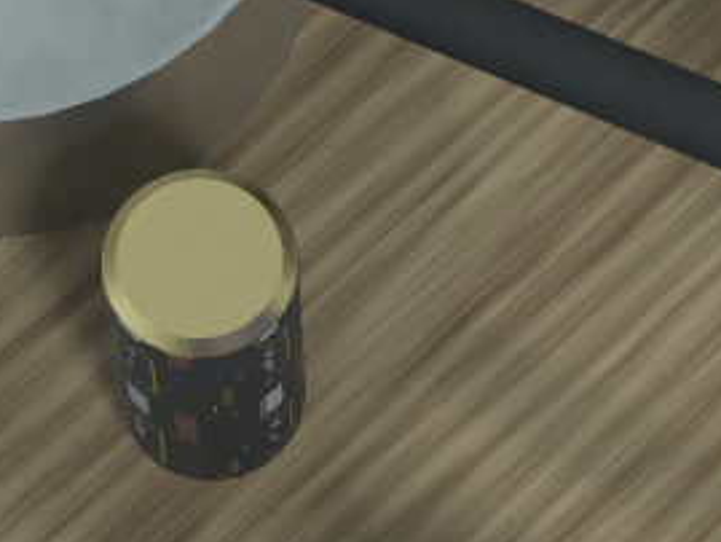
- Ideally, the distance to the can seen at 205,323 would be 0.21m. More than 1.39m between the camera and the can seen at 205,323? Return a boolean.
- true
